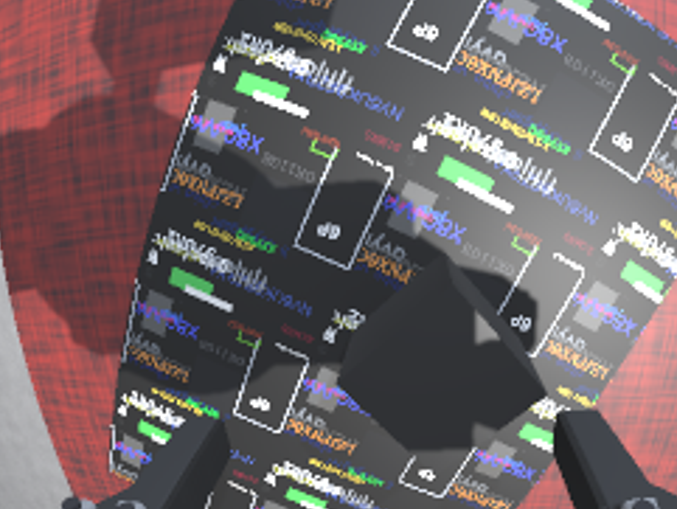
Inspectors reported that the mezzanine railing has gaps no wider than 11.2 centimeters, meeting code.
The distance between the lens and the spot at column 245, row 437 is 15.4 centimeters.
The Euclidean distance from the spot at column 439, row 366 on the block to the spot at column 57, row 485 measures 170.8 centimeters.
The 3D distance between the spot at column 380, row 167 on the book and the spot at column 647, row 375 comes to 11.3 centimeters.
